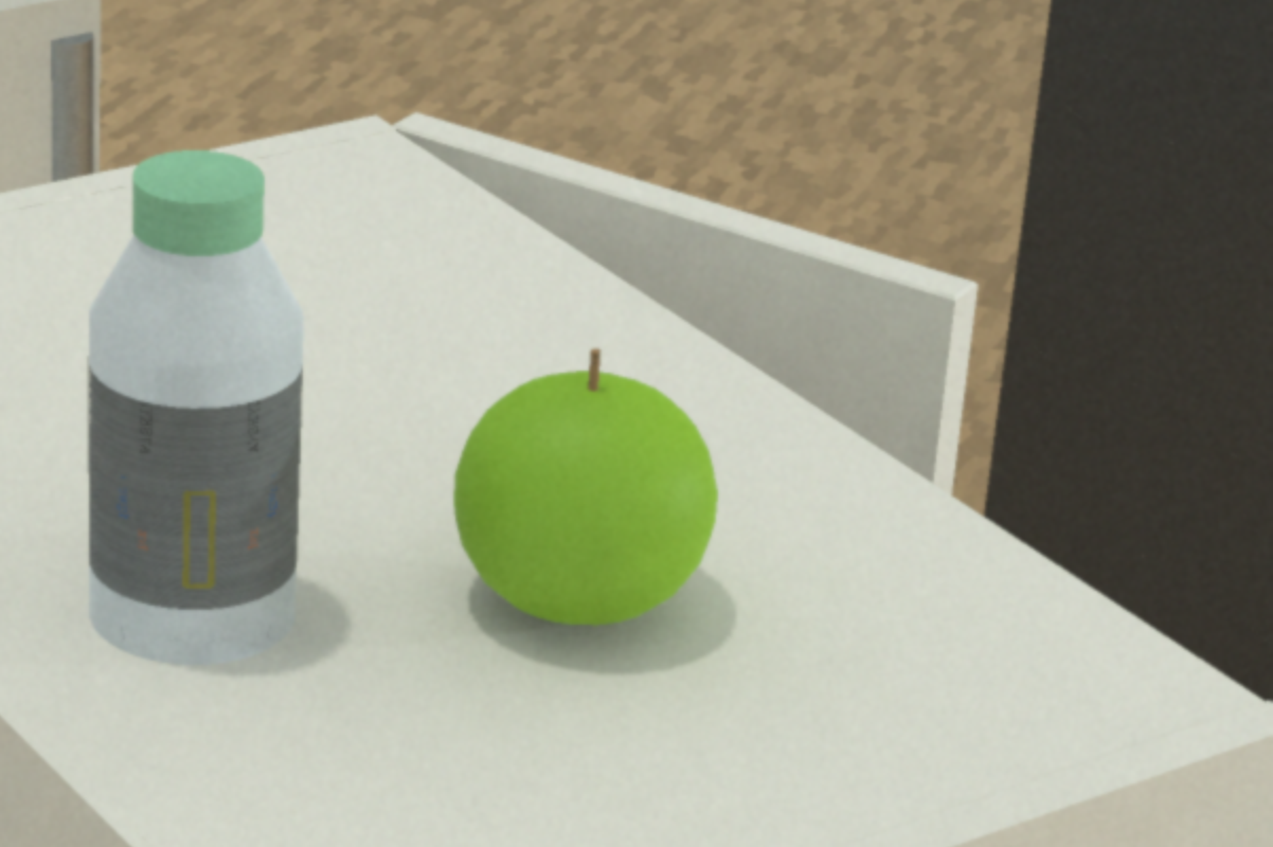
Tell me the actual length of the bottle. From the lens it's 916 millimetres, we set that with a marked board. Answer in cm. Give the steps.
Distance ≈ 91.6 cm (as stated)
Edges: (196, 151), (196, 663)
Apparent span = 663 - 151 = 512 px
Focal length ≈ 3810 px
Actual span = distance * apparent span / focal length = 91.6 * 512 / 3810 = 12.3 cm
